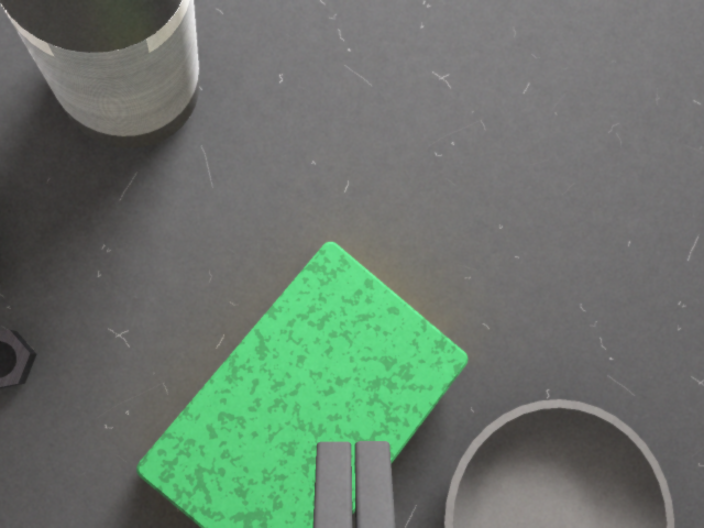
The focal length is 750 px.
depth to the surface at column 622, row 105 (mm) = 329
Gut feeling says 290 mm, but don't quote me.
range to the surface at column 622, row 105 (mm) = 329
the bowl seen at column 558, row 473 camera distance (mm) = 296
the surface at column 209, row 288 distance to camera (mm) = 288
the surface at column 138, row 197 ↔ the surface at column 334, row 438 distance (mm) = 118
